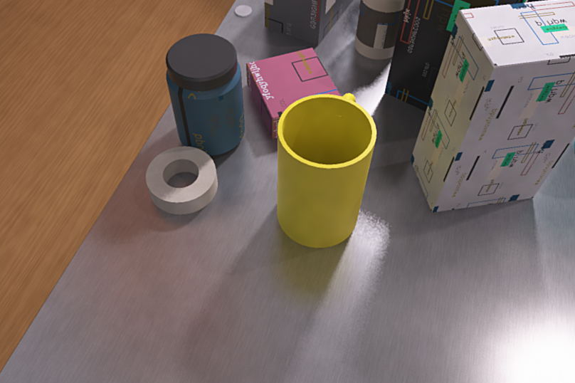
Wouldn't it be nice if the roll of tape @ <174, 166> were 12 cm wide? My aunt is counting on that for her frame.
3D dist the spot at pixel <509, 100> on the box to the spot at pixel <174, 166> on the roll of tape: 28.2 cm
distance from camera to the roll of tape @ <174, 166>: 49 cm
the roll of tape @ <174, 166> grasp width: 6 cm
